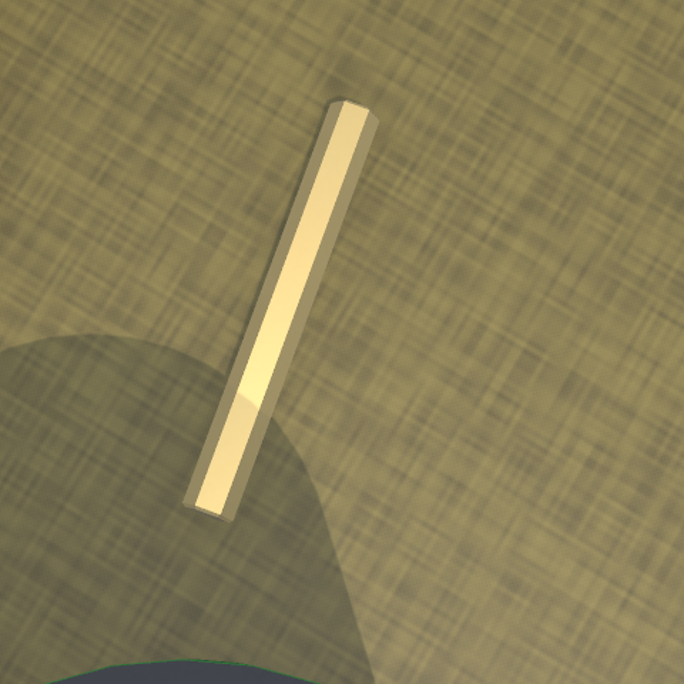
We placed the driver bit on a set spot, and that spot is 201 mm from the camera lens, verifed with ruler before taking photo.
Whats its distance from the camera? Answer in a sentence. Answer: The driver bit has a depth from the camera of 201 mm.
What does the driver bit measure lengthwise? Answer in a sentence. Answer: Along its longest axis, the driver bit measures 47 mm.
